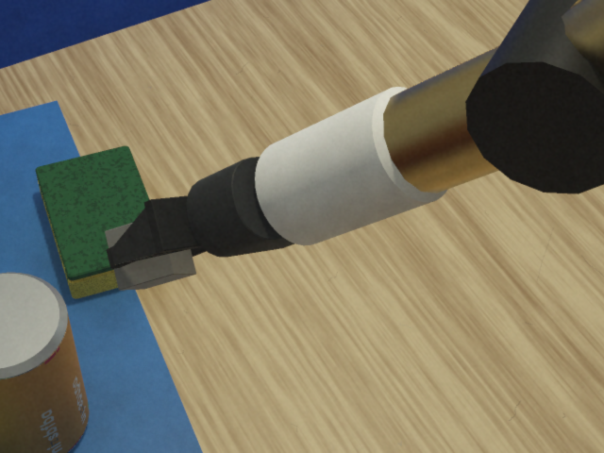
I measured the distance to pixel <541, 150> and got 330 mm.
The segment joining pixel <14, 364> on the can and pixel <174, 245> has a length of 152 mm.
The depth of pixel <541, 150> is 330 mm.
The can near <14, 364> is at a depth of 525 mm.
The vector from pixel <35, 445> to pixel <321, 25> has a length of 431 mm.
